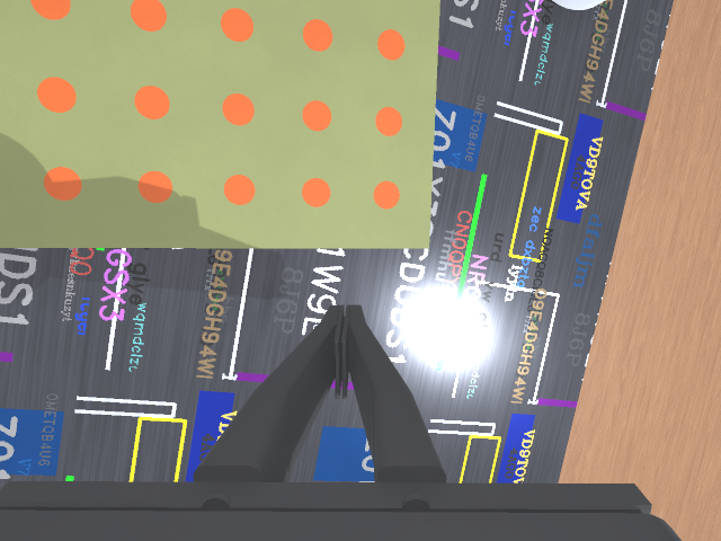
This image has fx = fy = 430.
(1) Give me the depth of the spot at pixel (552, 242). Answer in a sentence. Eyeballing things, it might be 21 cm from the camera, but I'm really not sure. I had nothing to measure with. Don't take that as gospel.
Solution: The scene depth at the spot at pixel (552, 242) is 25.3 cm.
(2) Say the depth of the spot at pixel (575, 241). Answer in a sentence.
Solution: Relative to the camera, the spot at pixel (575, 241) sits at a depth of 25.7 cm.
